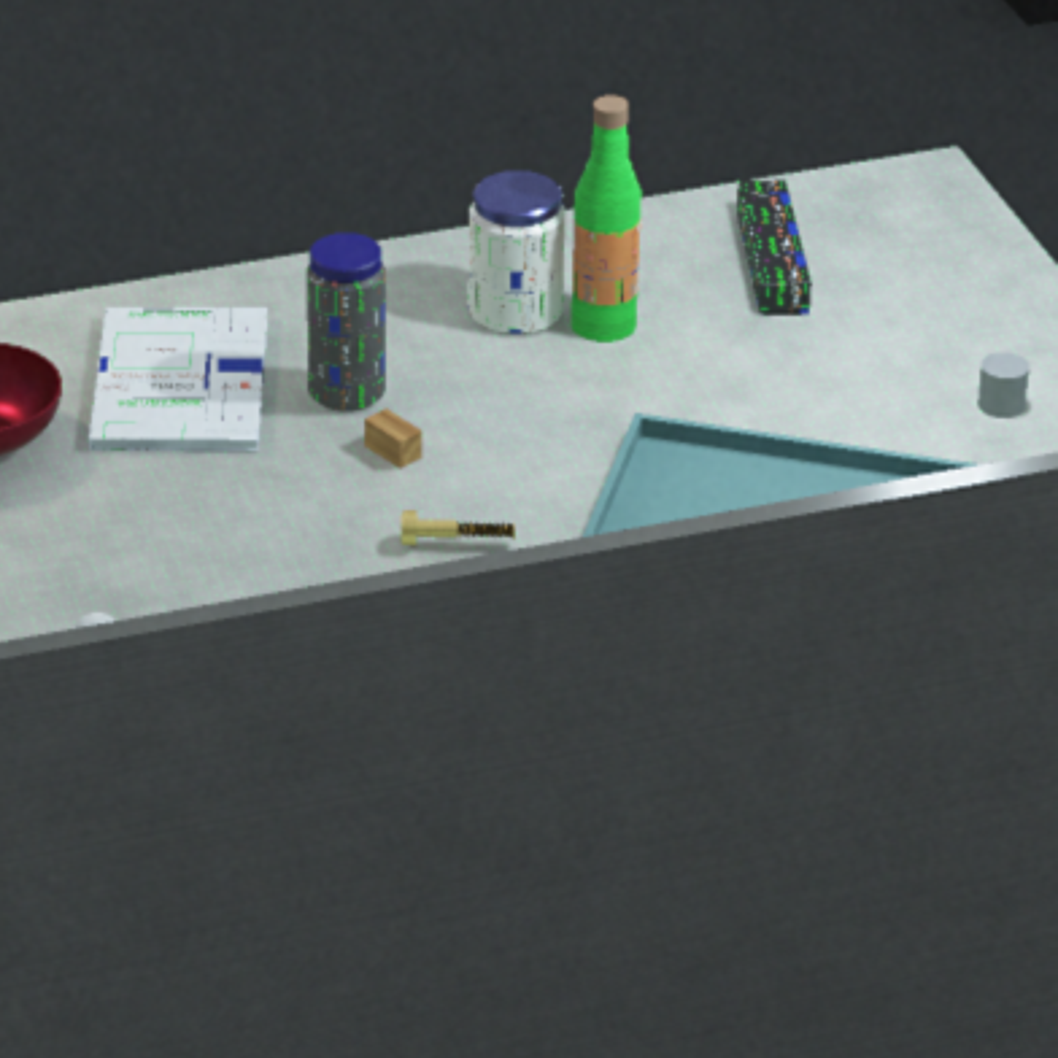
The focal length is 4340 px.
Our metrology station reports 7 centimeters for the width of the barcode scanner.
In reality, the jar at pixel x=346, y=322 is 7 centimeters wide.
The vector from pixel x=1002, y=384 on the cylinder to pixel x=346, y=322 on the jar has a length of 58 centimeters.
